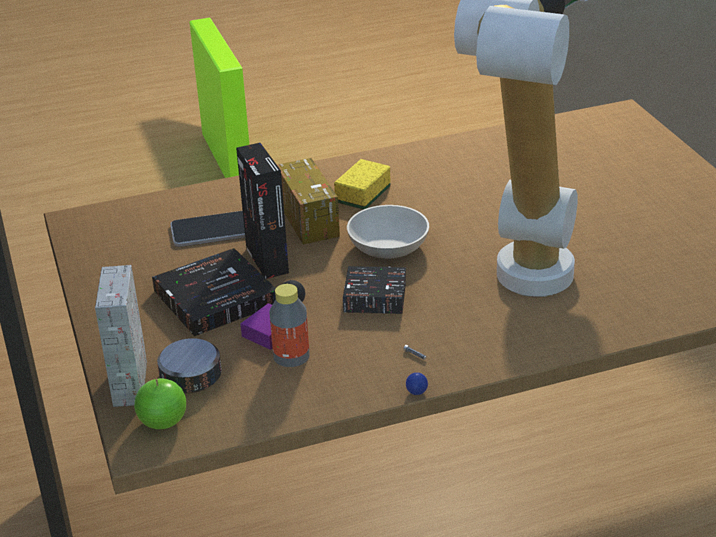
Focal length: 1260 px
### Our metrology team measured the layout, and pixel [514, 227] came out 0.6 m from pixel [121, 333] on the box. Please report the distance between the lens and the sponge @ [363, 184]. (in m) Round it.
2.1 m

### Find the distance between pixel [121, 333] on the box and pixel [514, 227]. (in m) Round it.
0.6 m

